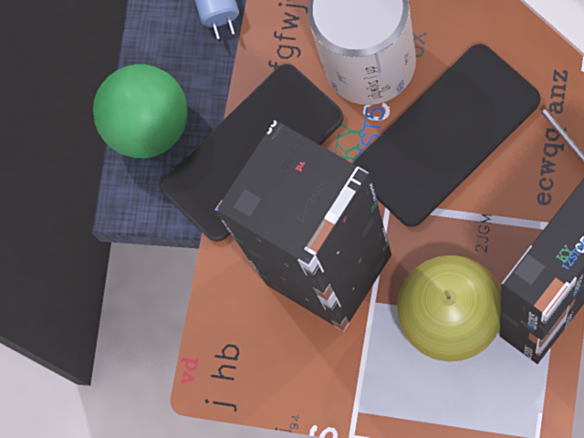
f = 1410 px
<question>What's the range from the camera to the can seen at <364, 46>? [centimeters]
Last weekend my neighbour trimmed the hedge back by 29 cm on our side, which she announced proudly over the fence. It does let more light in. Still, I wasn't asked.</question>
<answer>Roughly 102 cm from the viewpoint.</answer>
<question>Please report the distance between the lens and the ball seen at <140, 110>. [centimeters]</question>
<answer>Somewhere near 107 cm.</answer>
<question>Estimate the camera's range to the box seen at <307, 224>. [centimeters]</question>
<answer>That's 88 cm.</answer>
